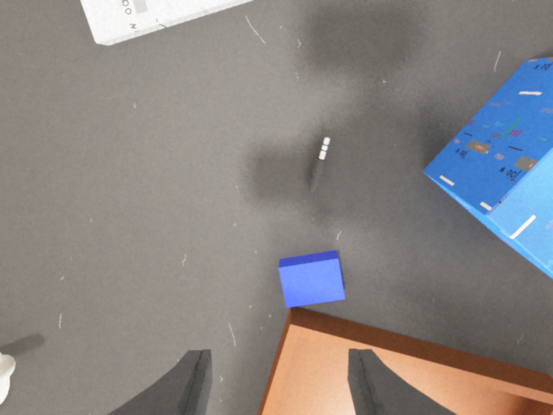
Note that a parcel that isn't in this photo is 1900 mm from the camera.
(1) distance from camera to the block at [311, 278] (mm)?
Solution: Roughly 291 mm
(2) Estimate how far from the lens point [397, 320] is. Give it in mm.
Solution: Roughly 312 mm
